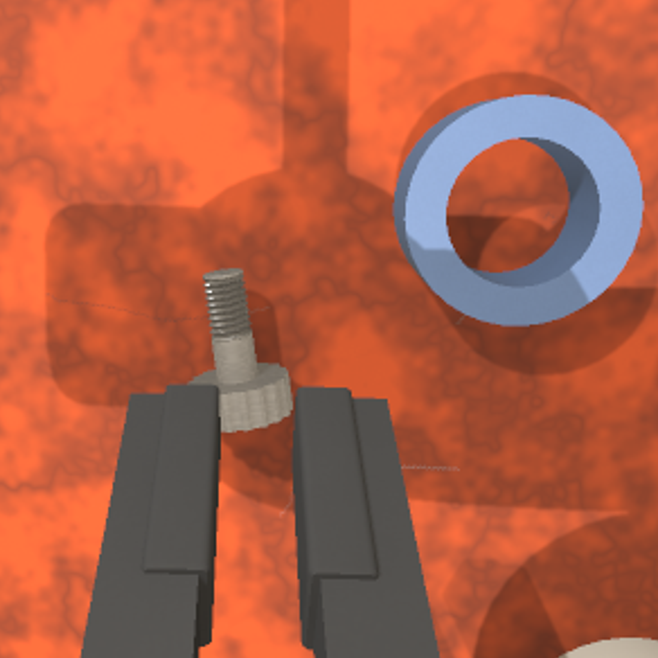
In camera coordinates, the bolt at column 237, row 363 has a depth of 185 millimetres.
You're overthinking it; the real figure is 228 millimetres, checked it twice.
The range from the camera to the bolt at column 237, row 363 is 228 millimetres.
